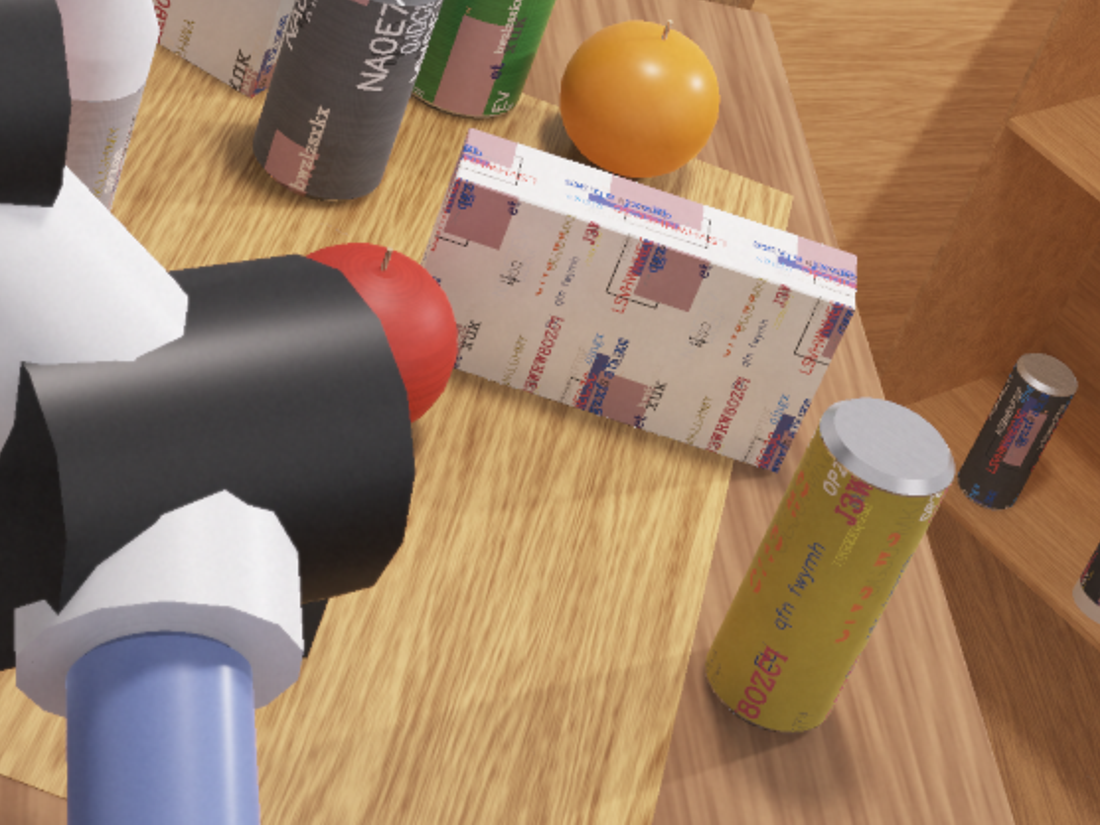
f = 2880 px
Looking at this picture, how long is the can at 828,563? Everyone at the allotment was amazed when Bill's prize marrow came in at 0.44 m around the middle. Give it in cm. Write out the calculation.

Distance ≈ 109.2 cm
Endpoints: (749, 723), (906, 409)
Size in pixels = √((906 − 749)² + (723 − 409)²) = 351 px
Real size = distance × size in pixels / focal length = 109.2 × 351 / 2880 = 13.3 cm
